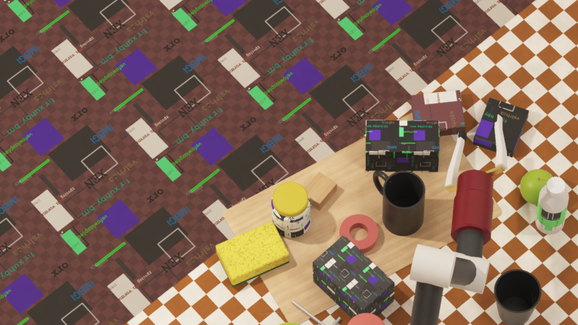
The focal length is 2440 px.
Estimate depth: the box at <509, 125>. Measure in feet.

14 ft.

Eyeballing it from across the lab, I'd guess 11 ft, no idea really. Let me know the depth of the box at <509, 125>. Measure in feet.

14 ft.

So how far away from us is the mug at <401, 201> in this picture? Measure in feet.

14 ft.

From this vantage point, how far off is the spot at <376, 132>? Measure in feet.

13 ft.

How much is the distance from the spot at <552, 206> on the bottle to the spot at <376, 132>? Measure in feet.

1 ft.

